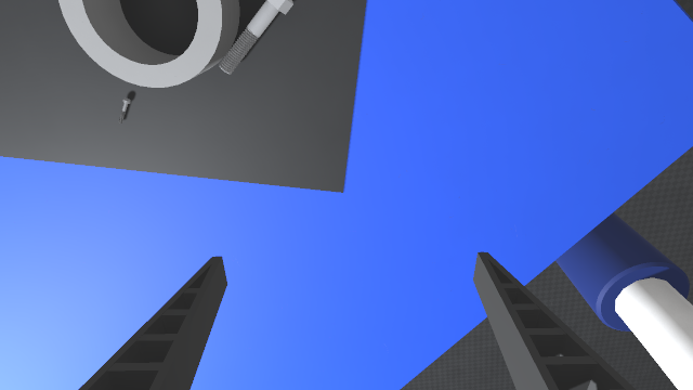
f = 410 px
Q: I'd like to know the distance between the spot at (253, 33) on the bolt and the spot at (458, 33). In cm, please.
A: 15.9cm
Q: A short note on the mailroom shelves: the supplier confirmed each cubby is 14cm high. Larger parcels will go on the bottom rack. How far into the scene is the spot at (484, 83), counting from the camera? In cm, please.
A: 33.8cm
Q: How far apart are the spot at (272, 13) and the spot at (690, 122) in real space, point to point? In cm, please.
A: 36.2cm
